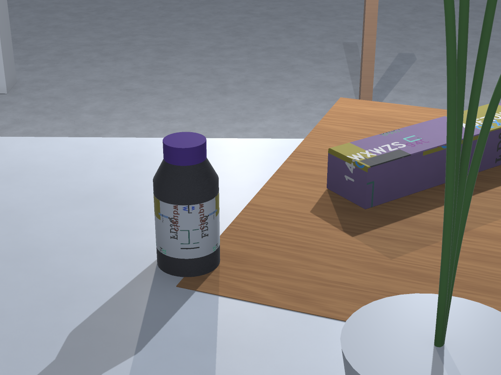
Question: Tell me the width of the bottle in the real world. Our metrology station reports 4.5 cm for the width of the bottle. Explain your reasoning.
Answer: True size = 4.5 cm (your figure)
There's nothing to calculate: the width is 4.5 cm.
